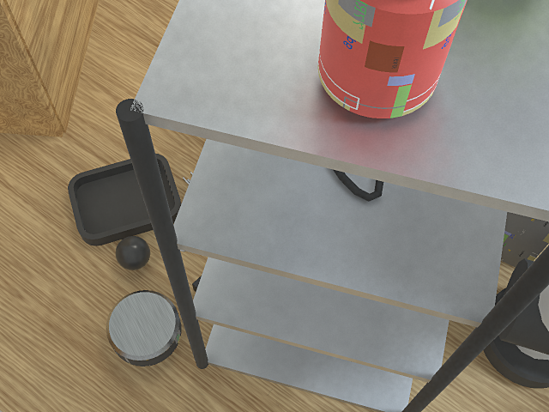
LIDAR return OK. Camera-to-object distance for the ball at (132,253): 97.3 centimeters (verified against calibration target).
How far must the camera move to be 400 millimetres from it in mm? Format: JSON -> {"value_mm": 573}
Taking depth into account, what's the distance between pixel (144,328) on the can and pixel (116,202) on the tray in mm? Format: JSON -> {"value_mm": 223}
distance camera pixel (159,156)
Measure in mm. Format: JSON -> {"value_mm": 1075}
